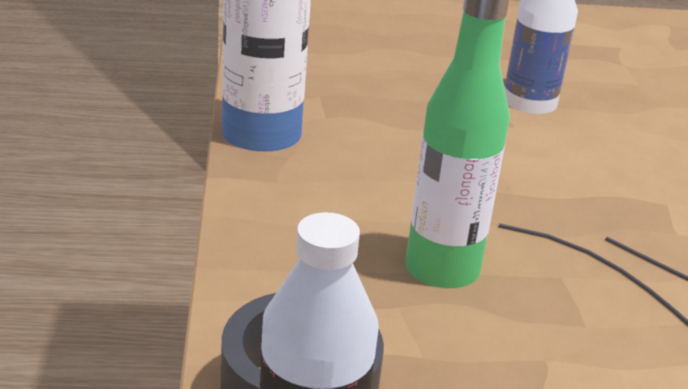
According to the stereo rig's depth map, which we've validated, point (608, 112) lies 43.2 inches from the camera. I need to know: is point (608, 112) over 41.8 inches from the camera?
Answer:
yes
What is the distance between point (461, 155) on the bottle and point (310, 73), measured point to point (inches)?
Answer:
16.4
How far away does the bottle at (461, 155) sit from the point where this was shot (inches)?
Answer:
29
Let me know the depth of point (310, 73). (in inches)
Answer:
44.1
